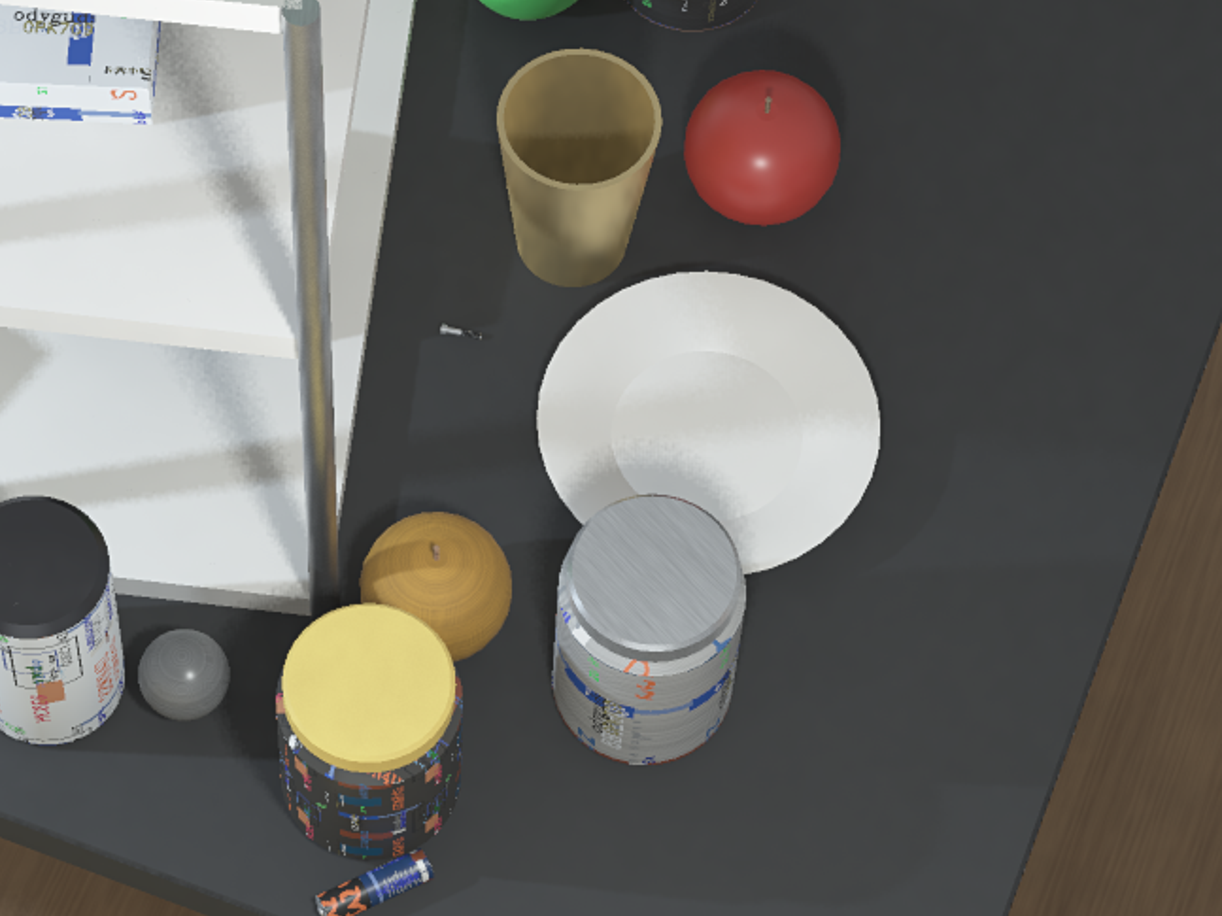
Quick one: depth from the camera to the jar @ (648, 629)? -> 1.91 meters
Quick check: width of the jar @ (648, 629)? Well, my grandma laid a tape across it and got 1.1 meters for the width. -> I think there's been a mix-up: it looks like 0.08 meters, not 1.1 meters.
